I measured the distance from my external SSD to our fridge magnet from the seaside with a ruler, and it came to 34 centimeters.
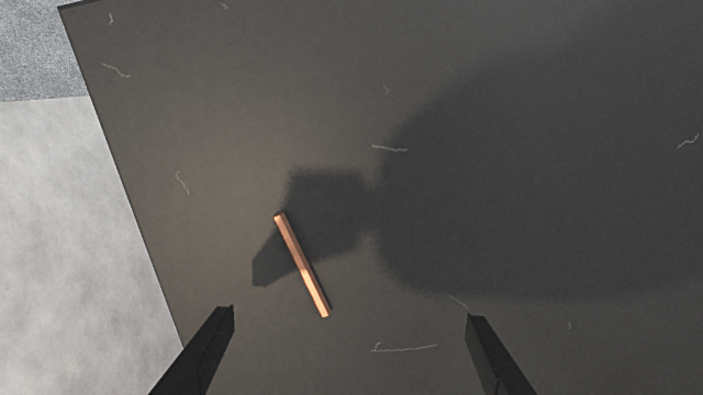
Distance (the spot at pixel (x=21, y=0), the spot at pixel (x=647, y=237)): 130 centimeters.
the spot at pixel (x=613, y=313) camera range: 17 centimeters.
